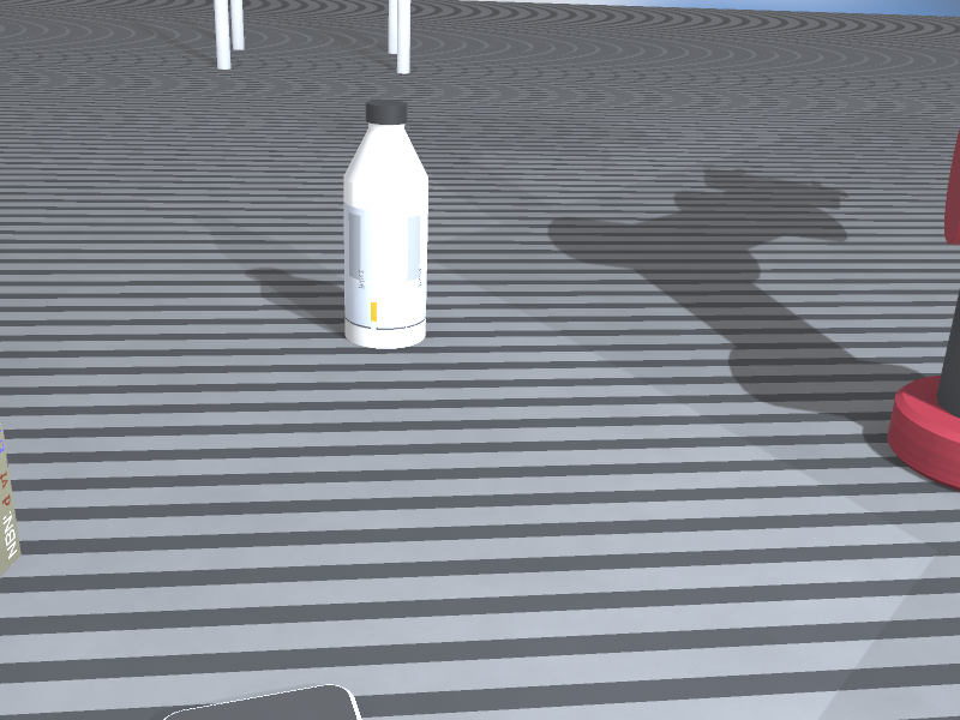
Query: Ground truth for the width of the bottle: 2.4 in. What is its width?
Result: 2.4 in
